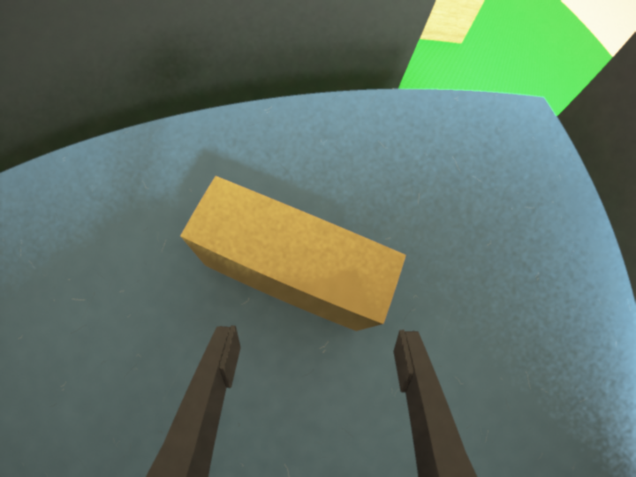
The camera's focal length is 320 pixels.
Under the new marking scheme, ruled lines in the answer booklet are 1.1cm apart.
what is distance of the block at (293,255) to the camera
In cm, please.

roughly 16.5cm

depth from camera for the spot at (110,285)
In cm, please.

roughly 20.5cm

